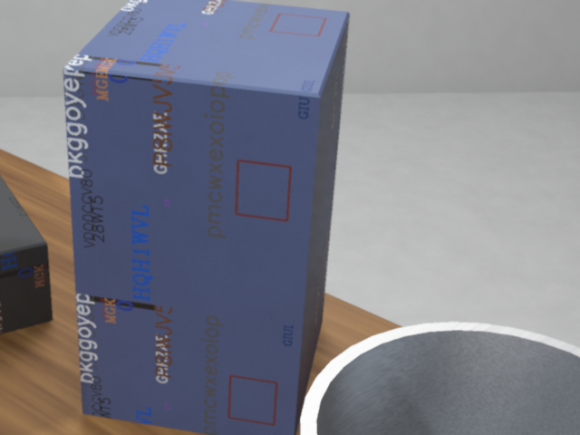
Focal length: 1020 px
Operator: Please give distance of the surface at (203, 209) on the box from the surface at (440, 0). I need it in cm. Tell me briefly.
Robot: About 247.4cm.
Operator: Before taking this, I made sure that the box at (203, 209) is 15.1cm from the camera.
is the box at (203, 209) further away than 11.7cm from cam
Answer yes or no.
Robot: Yes
